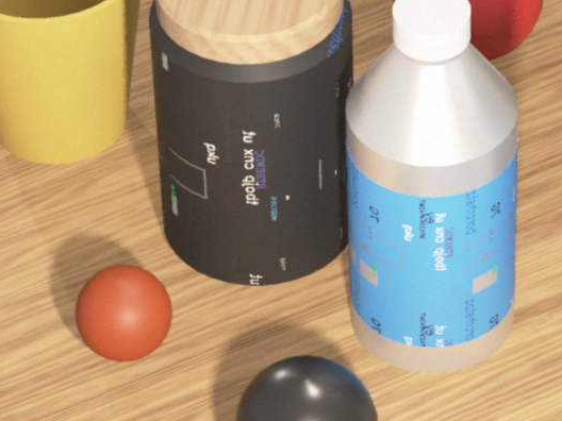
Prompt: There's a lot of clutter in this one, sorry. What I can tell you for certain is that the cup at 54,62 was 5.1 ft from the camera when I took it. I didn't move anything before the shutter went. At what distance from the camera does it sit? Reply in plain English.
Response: No need to estimate: it's 5.1 ft.

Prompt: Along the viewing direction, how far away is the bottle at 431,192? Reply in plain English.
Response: 4.7 ft from the camera.

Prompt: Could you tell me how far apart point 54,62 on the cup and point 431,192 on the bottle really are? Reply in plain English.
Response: It comes to 0.7 ft.

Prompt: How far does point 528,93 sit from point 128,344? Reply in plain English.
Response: 0.8 ft

